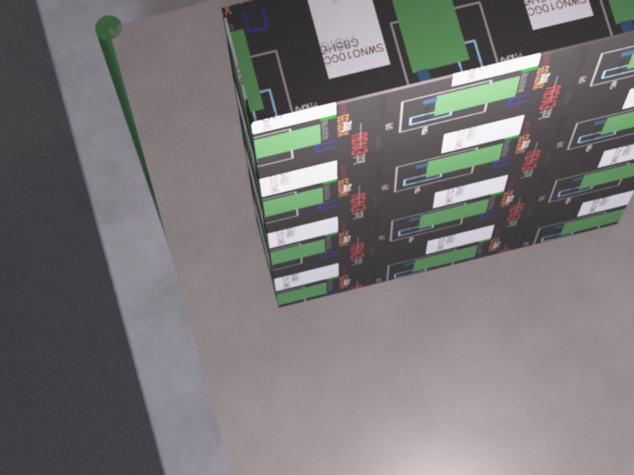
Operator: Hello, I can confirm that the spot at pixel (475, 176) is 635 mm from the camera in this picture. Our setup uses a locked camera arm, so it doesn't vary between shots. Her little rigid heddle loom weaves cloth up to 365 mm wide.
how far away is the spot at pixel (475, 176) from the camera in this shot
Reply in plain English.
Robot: Depth: 635 mm.
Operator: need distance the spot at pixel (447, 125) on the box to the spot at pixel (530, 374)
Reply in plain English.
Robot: Straight line: 186 mm.
